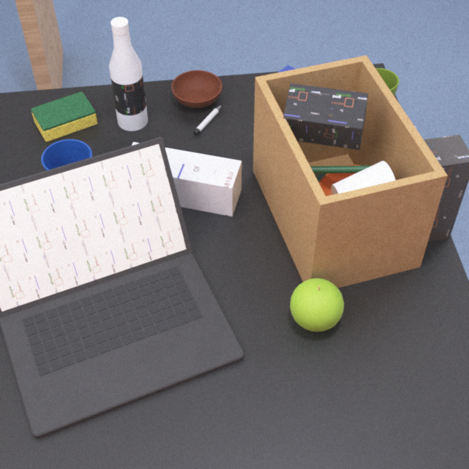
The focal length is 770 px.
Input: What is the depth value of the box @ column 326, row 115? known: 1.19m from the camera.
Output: 1.19m from the camera.
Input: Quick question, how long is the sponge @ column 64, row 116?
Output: 0.11m.
